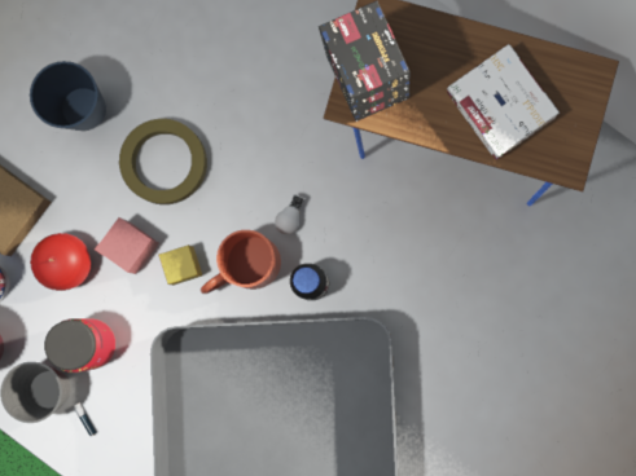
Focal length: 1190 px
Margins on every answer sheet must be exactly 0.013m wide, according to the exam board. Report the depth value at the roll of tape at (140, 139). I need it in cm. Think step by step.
True size ≈ 11.0 cm
Edge pixels: (119, 161), (206, 161)
Apparent size = 206 - 119 = 87 px
Depth = focal length × true size / apparent size = 1190 × 11.0 / 87 = 150.5 cm
